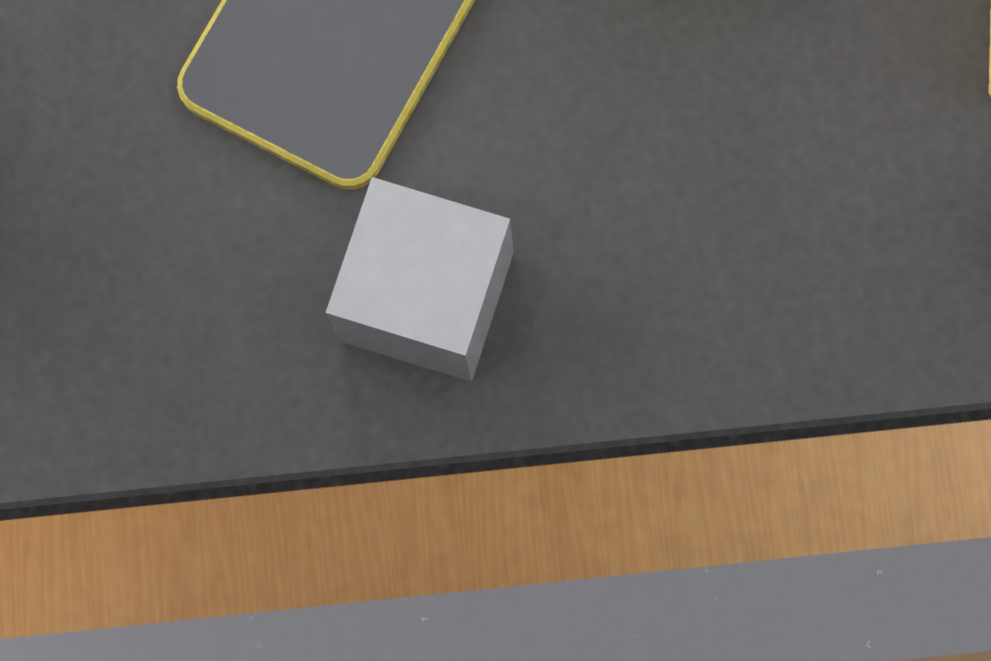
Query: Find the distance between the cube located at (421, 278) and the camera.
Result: 74 cm
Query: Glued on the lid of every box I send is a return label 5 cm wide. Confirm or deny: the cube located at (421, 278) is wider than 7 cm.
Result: No
